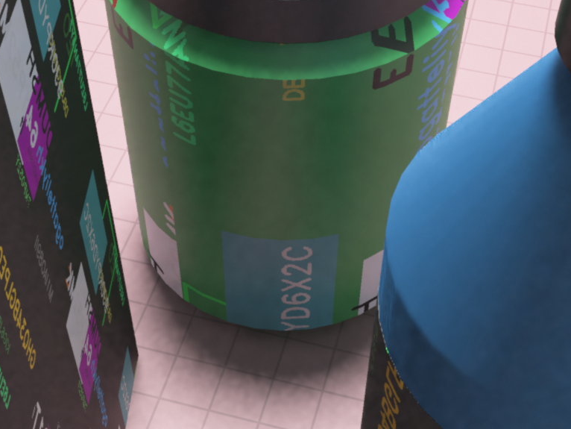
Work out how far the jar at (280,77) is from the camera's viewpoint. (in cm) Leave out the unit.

22

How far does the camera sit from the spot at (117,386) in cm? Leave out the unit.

26

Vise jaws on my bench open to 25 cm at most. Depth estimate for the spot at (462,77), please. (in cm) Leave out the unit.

36

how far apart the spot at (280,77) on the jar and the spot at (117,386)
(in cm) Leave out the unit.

9

